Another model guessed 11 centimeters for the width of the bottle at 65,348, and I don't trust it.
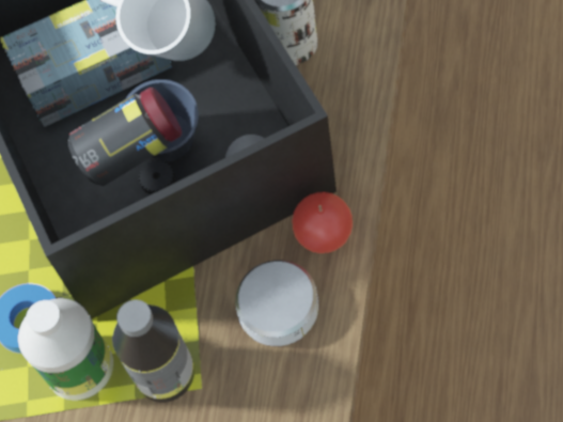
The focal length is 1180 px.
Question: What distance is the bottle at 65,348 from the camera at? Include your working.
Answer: Actual span ≈ 6.5 cm
Opposite edges: (35, 368), (95, 328)
Span in pixels = √((95 - 35)² + (368 - 328)²) = 72 px
Distance from the camera = focal length · actual span / span in pixels = 1180 · 6.5 / 72 = 106.5 cm
